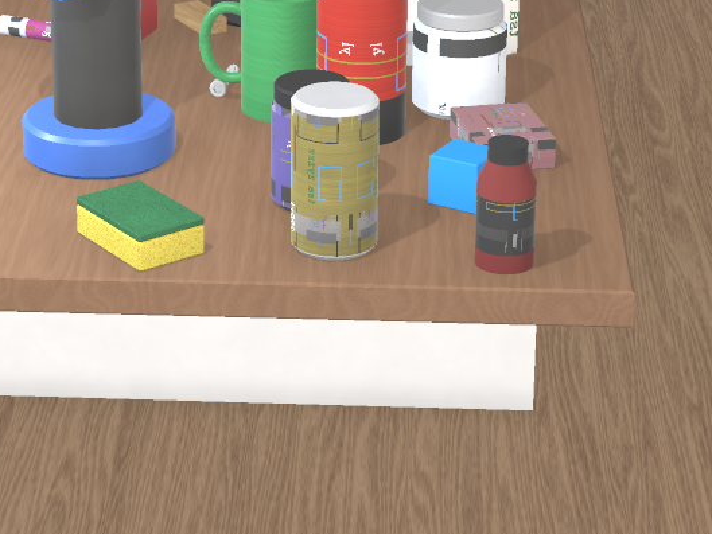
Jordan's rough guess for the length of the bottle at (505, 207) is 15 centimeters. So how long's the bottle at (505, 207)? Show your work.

Depth ~ 181.0 cm
Opposite edges: (503, 273), (508, 135)
Apparent span = sqrt((508 - 503)**2 + (273 - 135)**2) = 138 px
Focal length ~ 2460 px
Physical span = depth * apparent span / focal length = 181.0 * 138 / 2460 = 10.2 cm
